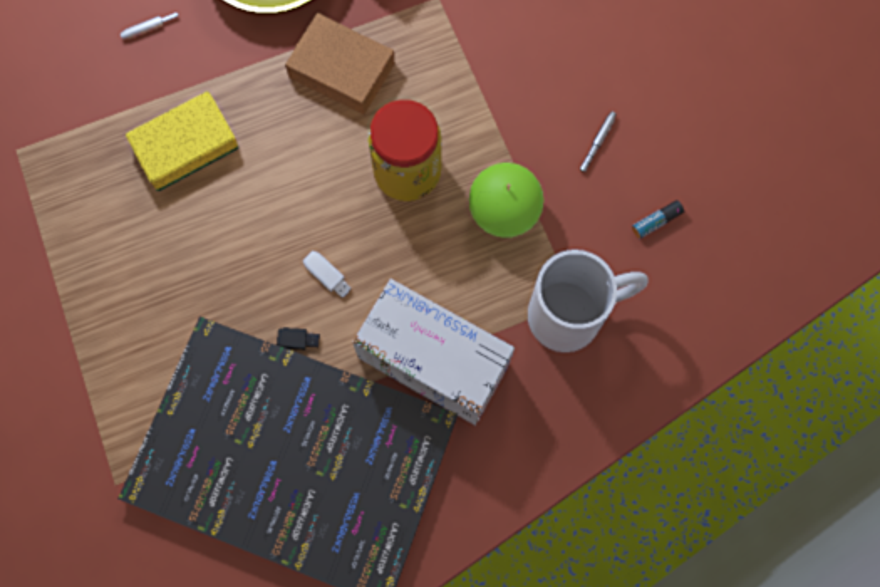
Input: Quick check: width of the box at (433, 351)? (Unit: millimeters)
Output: 70
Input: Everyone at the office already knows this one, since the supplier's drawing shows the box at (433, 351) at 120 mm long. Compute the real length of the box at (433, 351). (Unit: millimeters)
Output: 120
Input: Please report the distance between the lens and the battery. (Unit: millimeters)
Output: 1048
